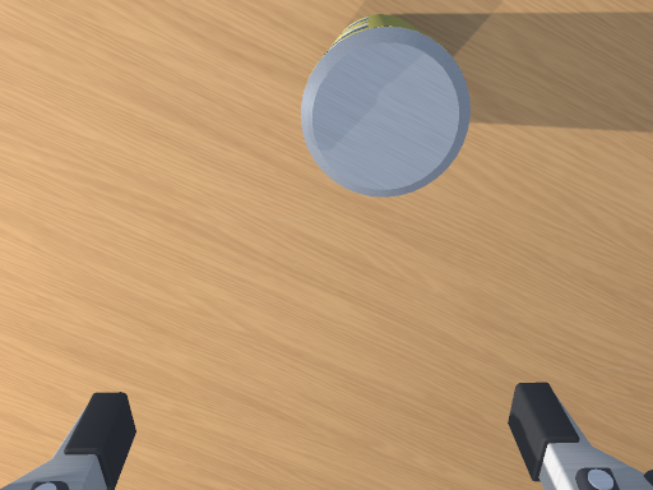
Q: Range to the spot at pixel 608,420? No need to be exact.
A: 15 inches
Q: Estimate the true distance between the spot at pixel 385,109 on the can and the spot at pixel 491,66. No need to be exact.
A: 6 inches
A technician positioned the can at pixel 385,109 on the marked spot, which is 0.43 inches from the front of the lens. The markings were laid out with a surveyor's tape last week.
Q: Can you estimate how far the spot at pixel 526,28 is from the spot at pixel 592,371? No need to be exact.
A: 9 inches
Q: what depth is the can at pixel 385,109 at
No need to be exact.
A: 0.43 inches can't be right. It looks like about 6 inches.
